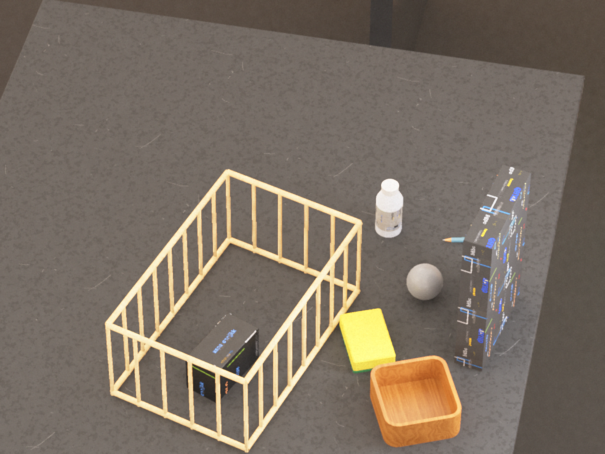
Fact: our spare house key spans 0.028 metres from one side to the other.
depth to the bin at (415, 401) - 4.26 metres
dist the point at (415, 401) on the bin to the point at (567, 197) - 1.7 metres
